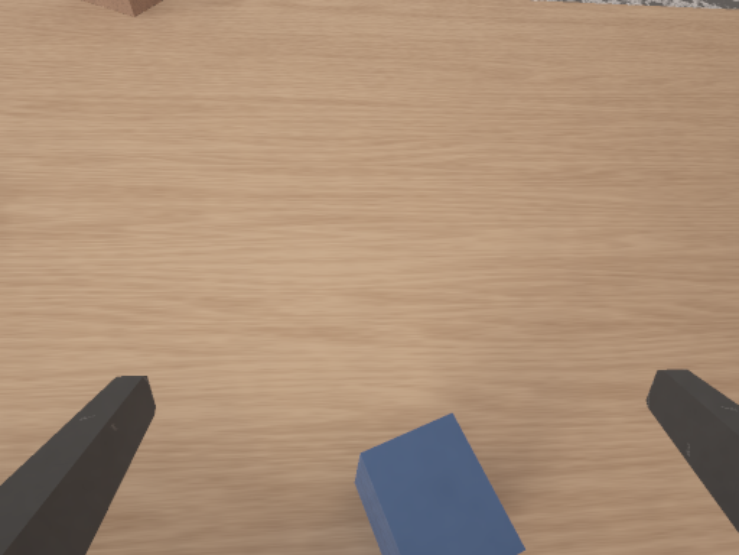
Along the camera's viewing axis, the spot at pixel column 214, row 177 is 277 millimetres out.
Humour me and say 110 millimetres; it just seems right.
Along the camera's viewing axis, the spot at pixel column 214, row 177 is 277 millimetres out.
